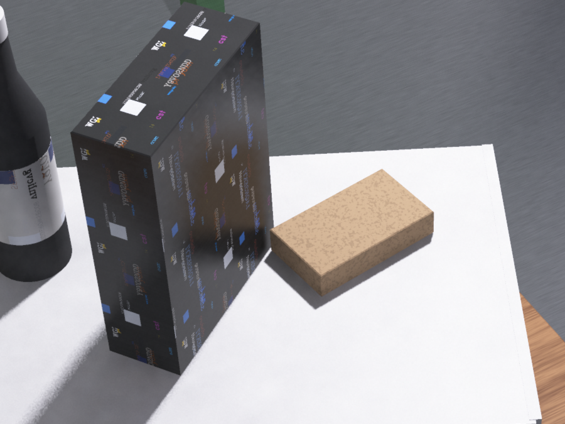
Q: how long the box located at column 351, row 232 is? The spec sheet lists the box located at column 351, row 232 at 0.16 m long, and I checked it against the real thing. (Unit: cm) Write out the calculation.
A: True span = 16.0 cm, as given
There's nothing to calculate: the length is 16.0 cm.
